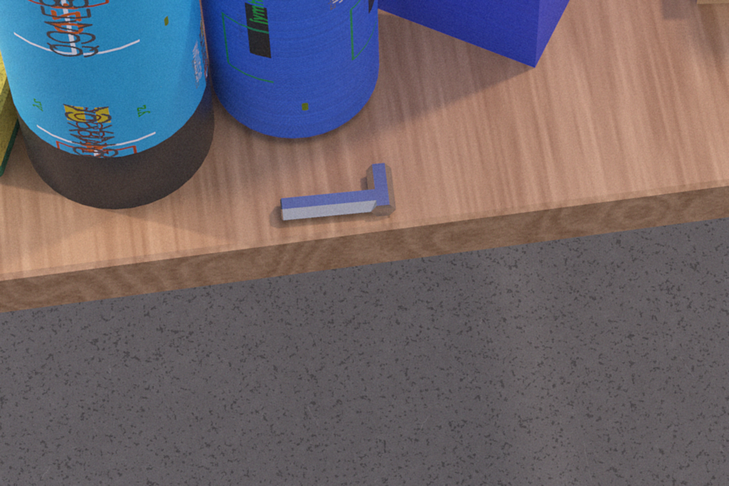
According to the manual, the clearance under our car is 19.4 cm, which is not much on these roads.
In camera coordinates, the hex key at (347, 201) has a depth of 101.9 cm.
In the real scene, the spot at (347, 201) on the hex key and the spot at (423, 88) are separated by 6.5 cm, point to point.
